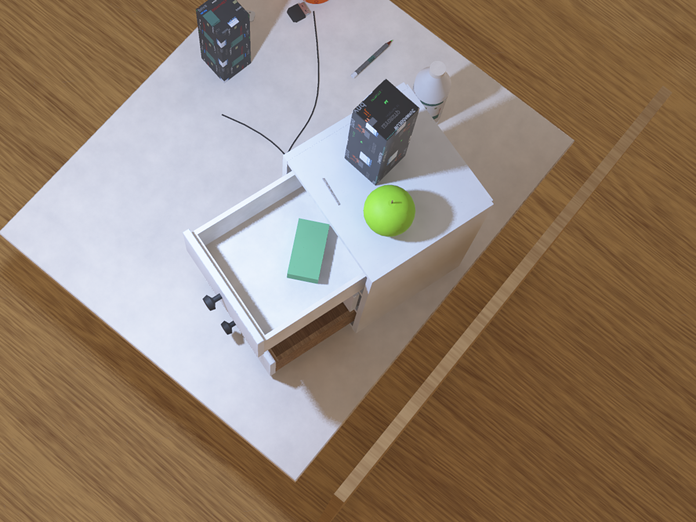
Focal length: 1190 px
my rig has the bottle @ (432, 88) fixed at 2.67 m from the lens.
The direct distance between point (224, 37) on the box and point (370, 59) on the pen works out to 0.41 m.
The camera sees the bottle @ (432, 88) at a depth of 2.67 m.
